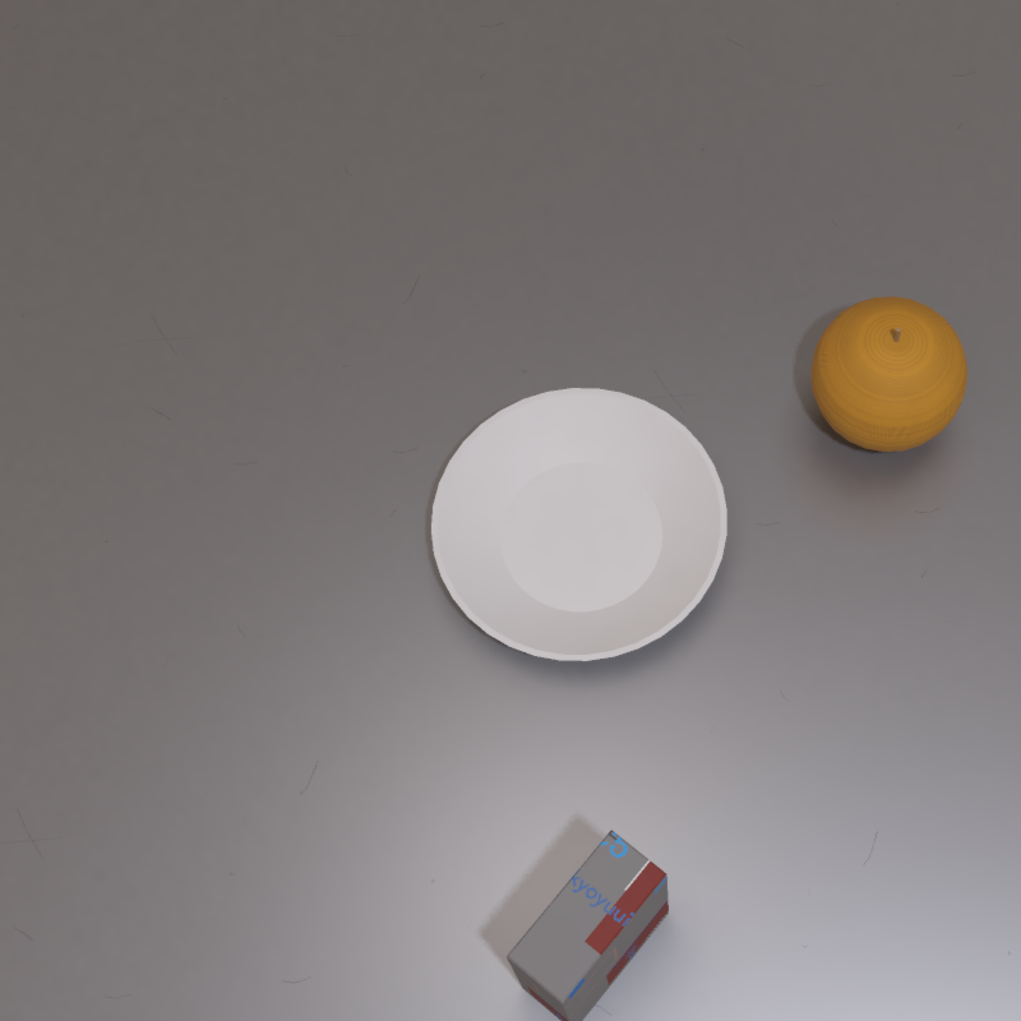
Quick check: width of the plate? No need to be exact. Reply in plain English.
Approximately 14 centimeters.
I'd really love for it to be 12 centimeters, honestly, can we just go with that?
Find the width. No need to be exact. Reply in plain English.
Close to 14 centimeters.
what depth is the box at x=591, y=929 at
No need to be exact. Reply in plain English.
Depth: 75 centimeters.
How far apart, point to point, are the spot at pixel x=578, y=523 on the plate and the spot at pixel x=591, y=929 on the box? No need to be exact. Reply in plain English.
Somewhere around 23 centimeters.
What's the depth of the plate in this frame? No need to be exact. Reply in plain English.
The plate sits about 91 centimeters away.
